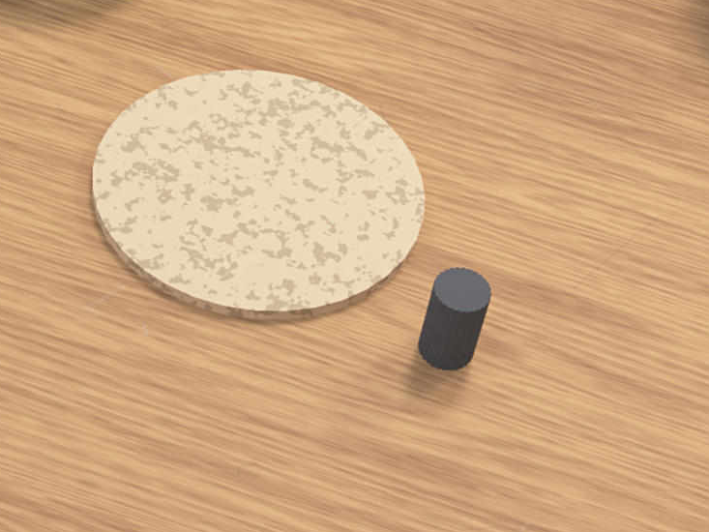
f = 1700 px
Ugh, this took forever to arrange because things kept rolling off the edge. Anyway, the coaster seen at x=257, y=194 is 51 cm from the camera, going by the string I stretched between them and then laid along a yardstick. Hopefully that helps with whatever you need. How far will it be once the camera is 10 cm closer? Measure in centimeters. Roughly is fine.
41 cm
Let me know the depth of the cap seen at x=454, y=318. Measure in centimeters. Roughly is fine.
roughly 46 cm
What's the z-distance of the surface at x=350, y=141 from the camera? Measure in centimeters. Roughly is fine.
roughly 53 cm
